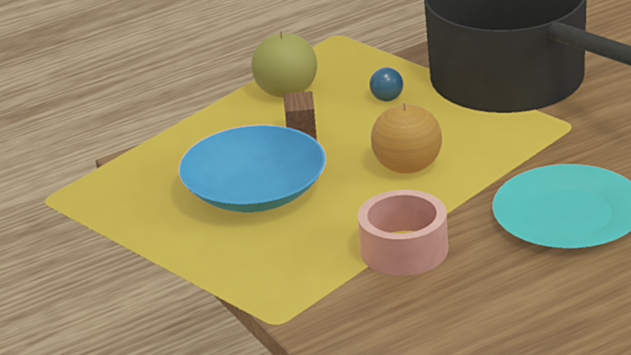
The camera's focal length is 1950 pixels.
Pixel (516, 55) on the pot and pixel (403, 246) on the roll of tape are 1.2 feet apart.
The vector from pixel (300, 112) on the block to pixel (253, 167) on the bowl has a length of 0.3 feet.
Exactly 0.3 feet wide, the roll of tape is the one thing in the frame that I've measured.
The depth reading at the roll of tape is 6.6 feet.
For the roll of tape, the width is 0.3 feet.
